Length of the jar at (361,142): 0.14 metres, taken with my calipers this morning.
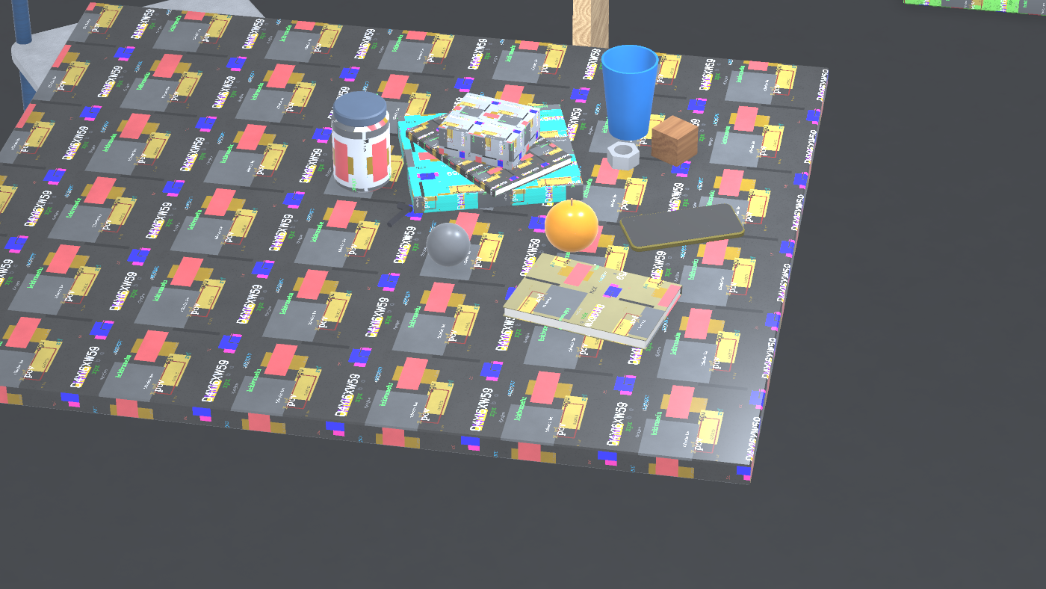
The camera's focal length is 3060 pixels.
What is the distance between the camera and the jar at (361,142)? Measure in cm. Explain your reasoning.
Real size ≈ 14.0 cm (from the question)
Edges: (358, 91), (363, 192)
Apparent size = √((363 − 358)² + (192 − 91)²) = 101 px
Distance = focal length × real size ÷ apparent size = 3060 × 14.0 ÷ 101 = 424.2 cm
